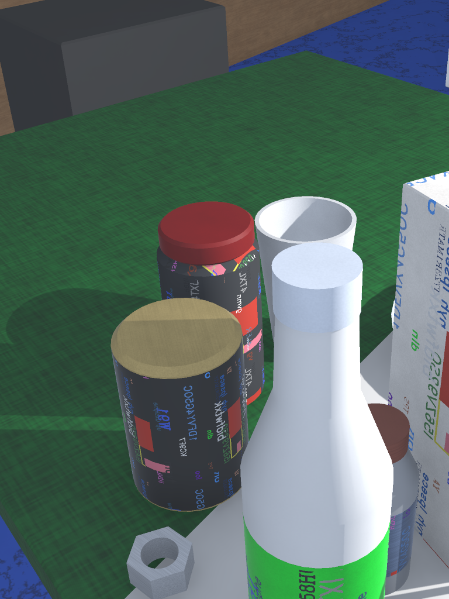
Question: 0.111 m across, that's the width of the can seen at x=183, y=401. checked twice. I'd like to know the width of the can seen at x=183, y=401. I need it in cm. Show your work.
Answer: Physical span: about 11.1 cm, as given
No estimate is needed, so the answer is 11.1 cm.
